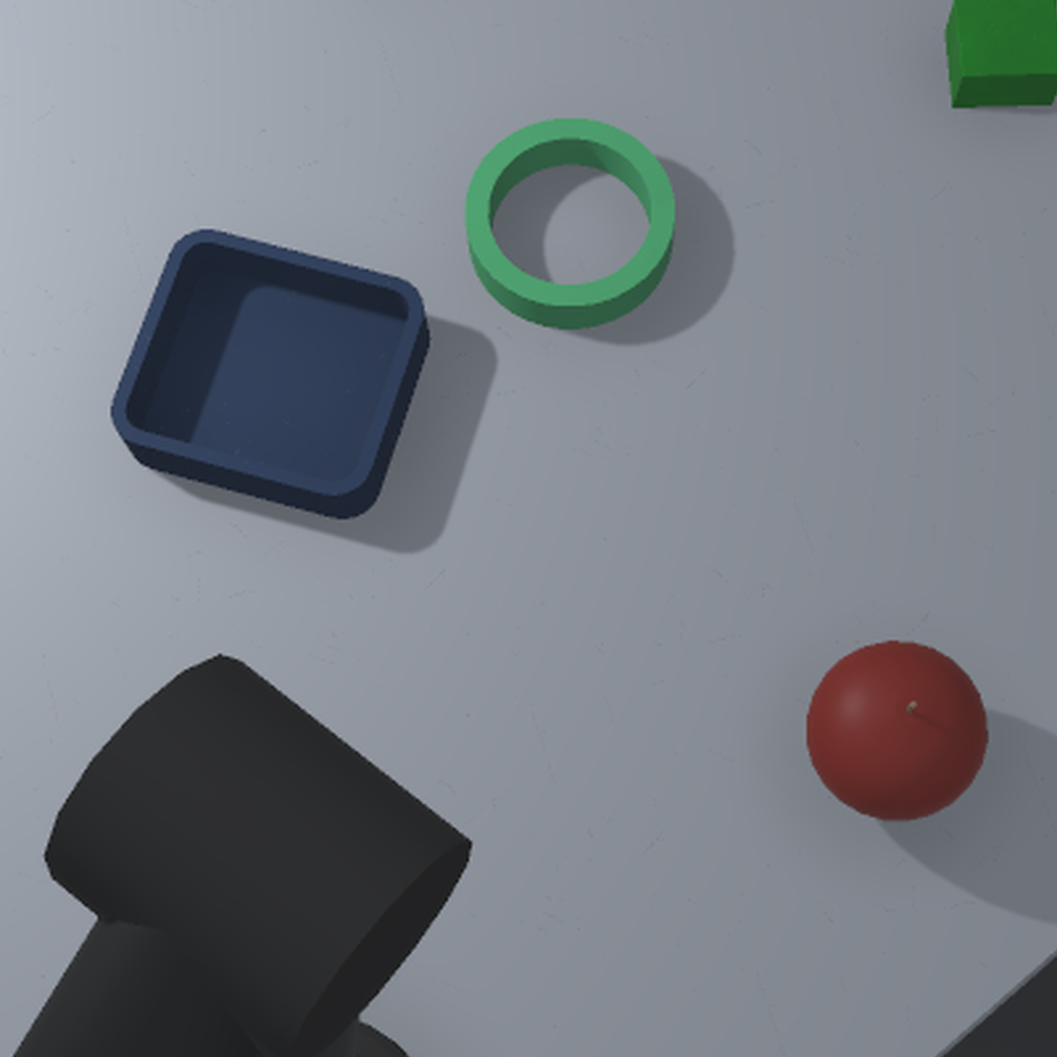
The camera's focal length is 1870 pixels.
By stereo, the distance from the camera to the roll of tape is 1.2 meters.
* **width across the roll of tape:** 0.13 meters.
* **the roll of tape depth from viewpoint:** 1.2 meters.
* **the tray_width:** 0.17 meters.
